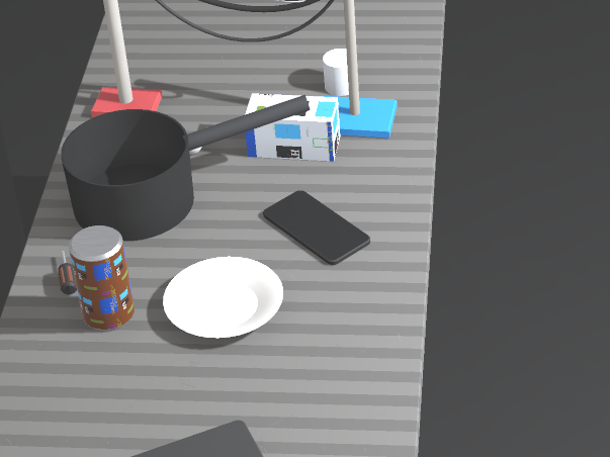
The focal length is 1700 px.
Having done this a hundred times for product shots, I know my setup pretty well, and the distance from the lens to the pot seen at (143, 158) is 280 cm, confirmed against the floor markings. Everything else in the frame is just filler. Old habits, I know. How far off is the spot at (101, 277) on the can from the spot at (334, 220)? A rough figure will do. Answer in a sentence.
A string stretched from the spot at (101, 277) on the can to the spot at (334, 220) would measure 41 cm.
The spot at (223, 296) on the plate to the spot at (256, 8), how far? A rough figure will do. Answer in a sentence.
Between the spot at (223, 296) on the plate and the spot at (256, 8), the distance is 51 cm.
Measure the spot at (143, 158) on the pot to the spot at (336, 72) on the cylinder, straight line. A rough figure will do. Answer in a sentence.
The segment joining the spot at (143, 158) on the pot and the spot at (336, 72) on the cylinder has a length of 37 cm.
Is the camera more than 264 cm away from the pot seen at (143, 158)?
Yes.
